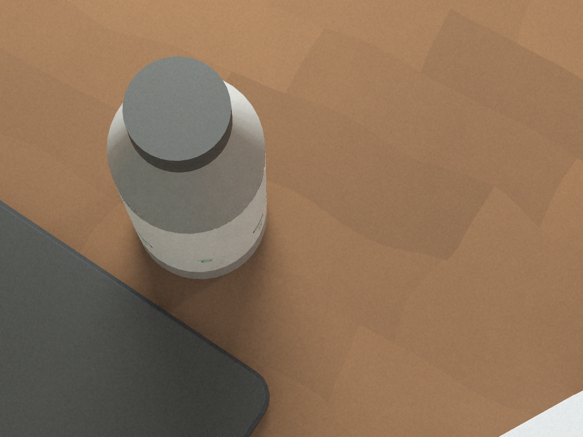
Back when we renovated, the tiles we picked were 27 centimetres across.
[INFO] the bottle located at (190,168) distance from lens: 41 centimetres.
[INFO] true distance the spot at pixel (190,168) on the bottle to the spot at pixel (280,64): 15 centimetres.
